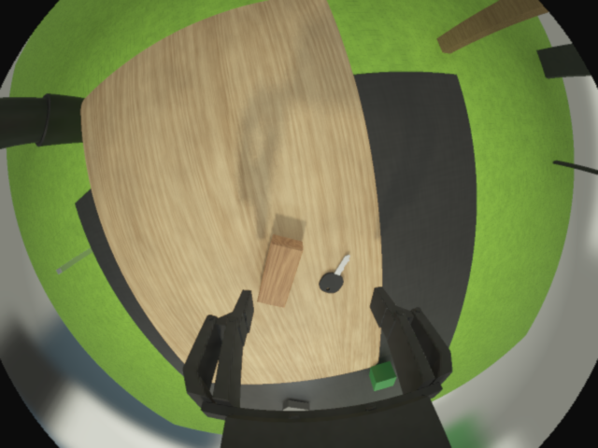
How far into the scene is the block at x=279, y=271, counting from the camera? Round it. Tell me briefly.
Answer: Around 17 cm.
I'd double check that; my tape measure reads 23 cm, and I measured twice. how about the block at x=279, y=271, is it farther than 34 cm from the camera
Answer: nope
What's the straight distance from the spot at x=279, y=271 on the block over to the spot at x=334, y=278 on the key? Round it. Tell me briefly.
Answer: Straight line: 8 cm.
